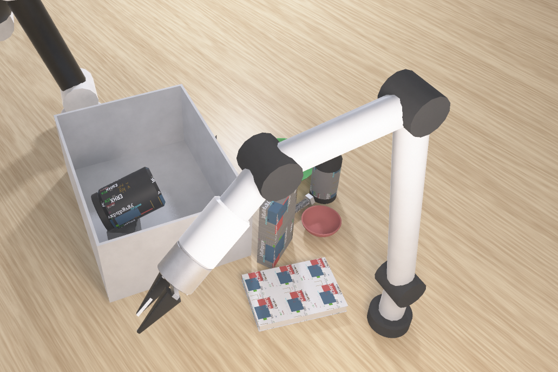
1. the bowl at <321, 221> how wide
Probably around 8.4cm.
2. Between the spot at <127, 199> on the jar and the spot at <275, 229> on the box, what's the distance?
Around 29cm, point to point.
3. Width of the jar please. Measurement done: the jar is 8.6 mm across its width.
That 8.6 mm doesn't fit this picture. I'd estimate 8.6cm.
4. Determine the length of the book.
Around 17.6cm, longest side.
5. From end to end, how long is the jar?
It comes to about 12.6cm.
